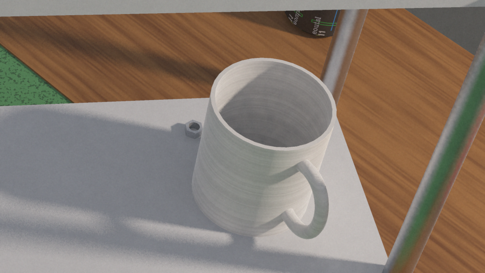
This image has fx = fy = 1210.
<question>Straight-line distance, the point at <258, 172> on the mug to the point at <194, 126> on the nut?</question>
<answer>approximately 5 inches</answer>
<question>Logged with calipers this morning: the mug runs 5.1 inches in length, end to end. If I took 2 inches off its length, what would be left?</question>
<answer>3.1 inches</answer>
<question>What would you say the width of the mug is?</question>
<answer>approximately 3.5 inches</answer>
